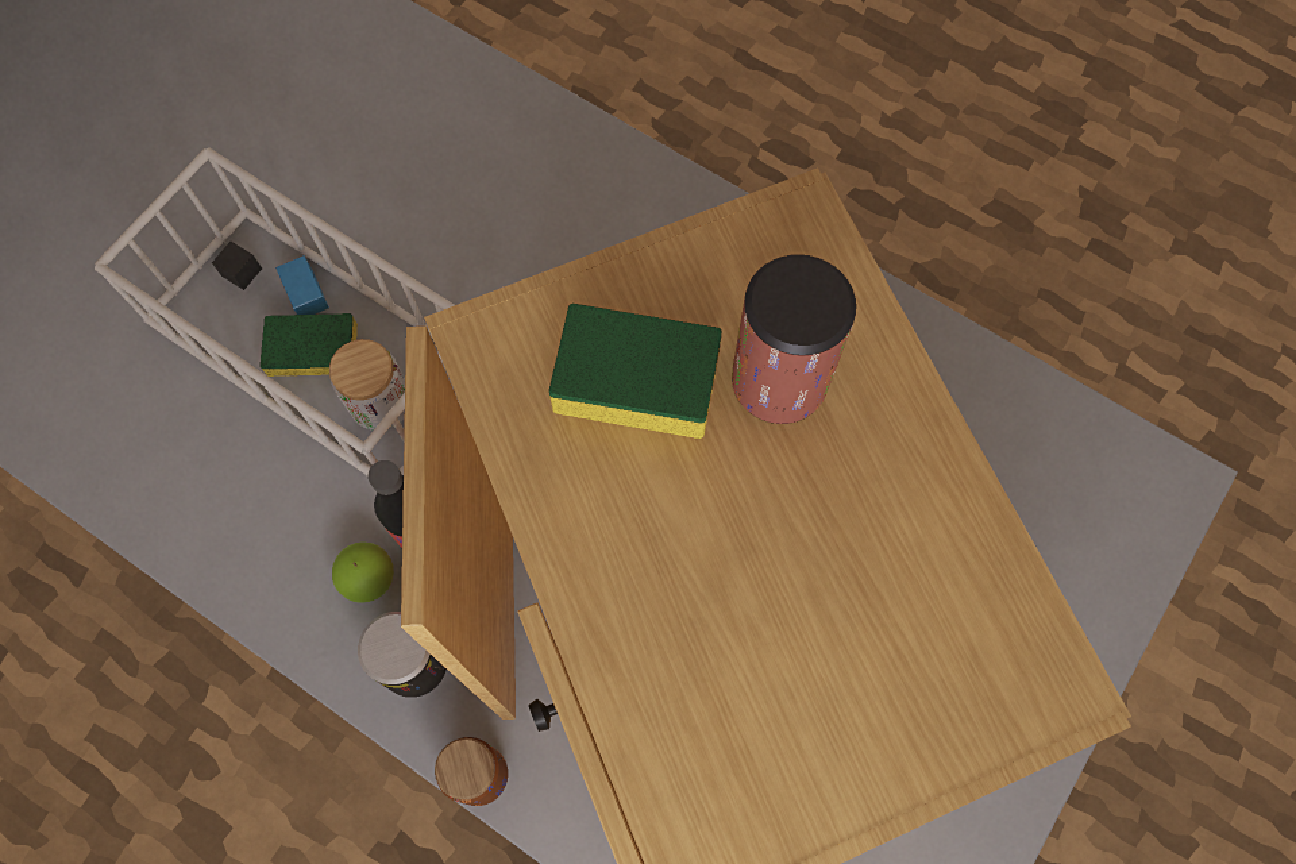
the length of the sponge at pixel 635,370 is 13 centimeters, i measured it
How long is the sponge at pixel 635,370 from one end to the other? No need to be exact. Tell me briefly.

I'll go with the given 13 centimeters.

